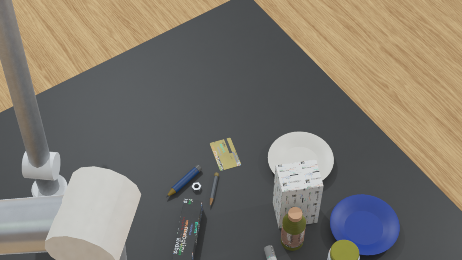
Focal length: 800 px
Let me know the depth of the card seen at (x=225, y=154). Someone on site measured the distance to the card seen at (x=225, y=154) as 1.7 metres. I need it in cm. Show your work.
Depth ≈ 170.0 cm, as given
There's nothing to calculate: the depth is 170.0 cm.
